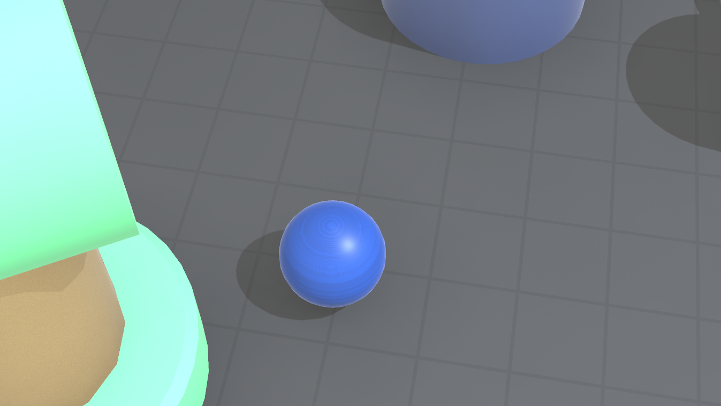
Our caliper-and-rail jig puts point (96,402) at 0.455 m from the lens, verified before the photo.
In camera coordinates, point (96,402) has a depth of 0.455 m.
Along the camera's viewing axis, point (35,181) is 0.303 m out.
